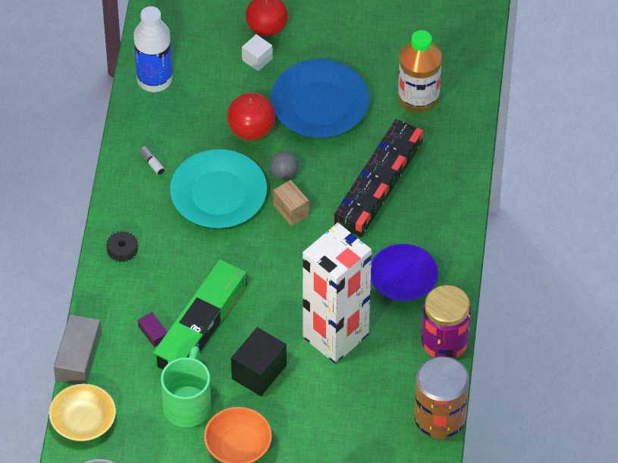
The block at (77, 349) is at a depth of 4.54 m.
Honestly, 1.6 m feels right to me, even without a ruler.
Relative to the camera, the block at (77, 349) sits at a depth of 4.54 m.
